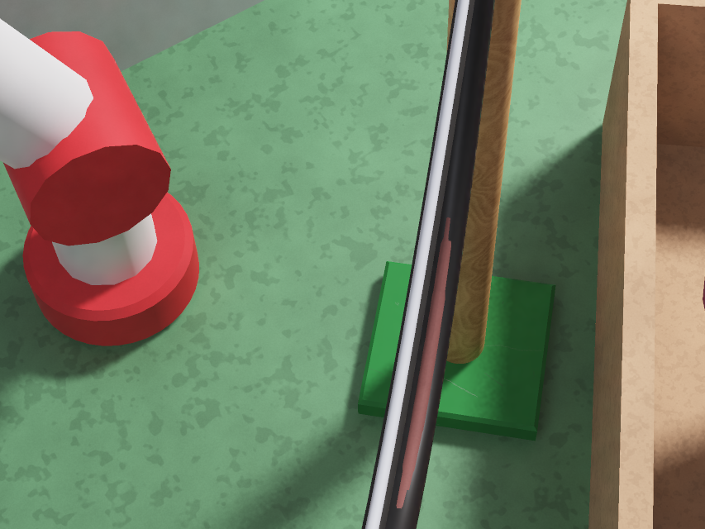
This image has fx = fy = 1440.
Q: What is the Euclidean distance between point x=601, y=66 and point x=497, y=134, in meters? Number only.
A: 0.305
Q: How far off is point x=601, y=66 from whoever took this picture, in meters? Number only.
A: 0.863
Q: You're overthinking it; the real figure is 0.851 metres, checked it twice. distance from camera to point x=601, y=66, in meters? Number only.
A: 0.851
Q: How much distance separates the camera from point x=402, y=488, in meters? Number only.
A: 0.45
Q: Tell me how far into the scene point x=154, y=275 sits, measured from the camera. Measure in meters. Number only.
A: 0.742
